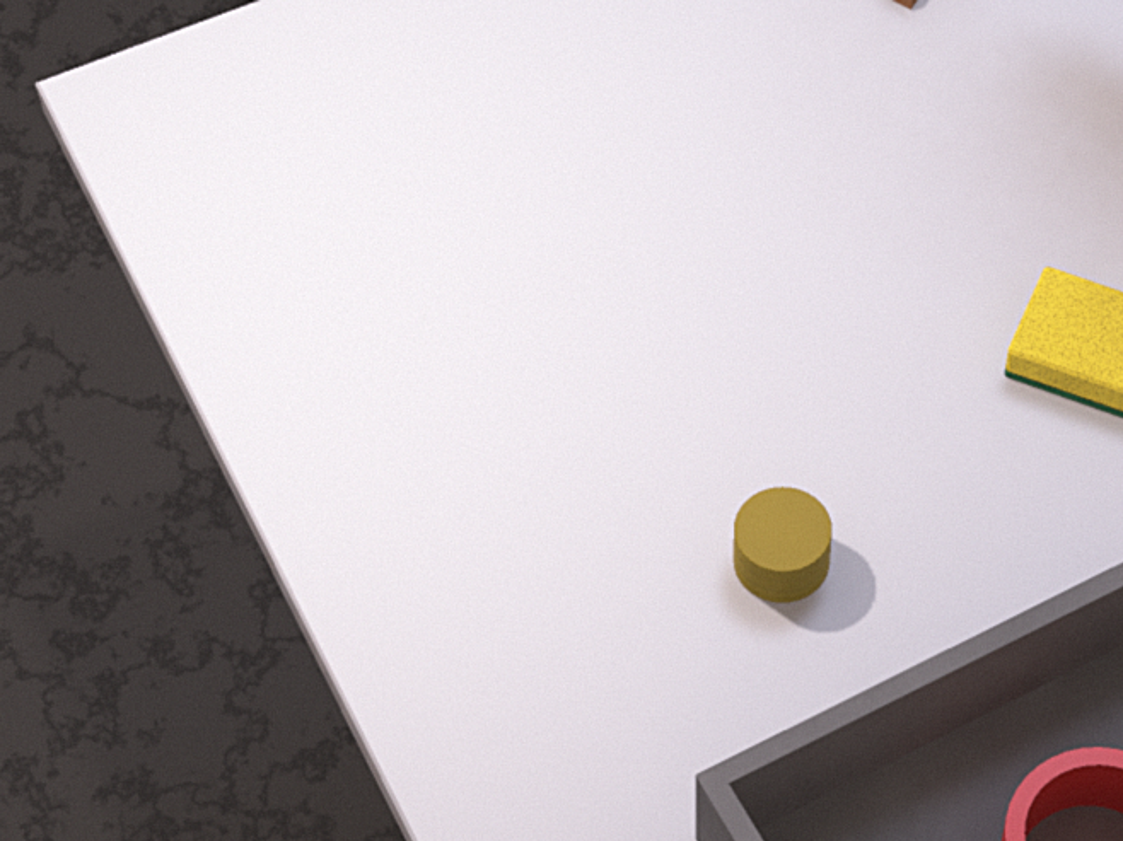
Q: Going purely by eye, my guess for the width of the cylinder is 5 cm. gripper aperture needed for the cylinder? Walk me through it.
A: Depth ~ 160.2 cm
Endpoints: (734, 545), (830, 545)
Size in pixels = 830 - 734 = 96 px
Focal length ~ 3110 px
Actual size = depth * size in pixels / focal length = 160.2 * 96 / 3110 = 4.9 cm
